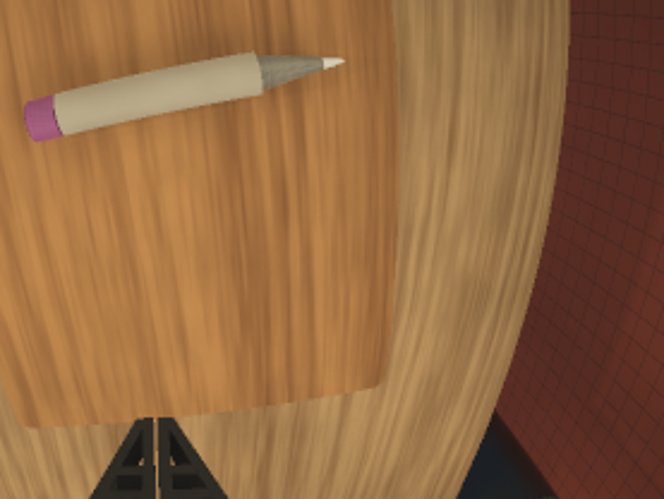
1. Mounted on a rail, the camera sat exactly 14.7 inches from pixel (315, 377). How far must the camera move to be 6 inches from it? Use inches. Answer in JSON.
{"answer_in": 8.7}
